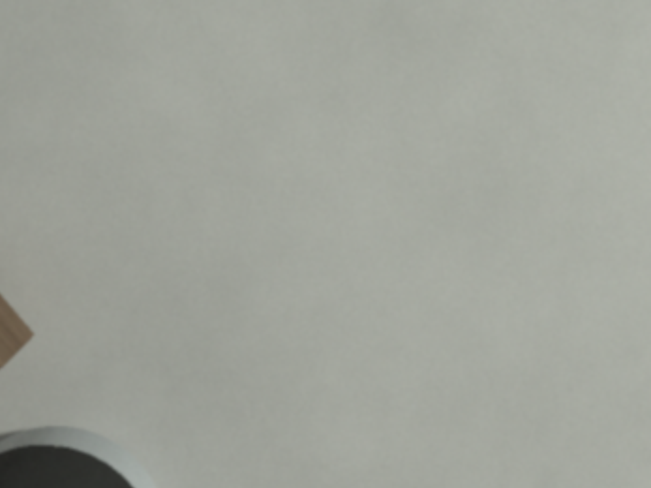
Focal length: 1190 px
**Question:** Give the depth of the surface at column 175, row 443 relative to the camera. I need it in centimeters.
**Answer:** 38.1 cm.

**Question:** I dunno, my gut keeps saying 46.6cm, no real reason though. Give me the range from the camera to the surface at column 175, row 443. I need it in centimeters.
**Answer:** Roughly 38.1 cm from the viewpoint.

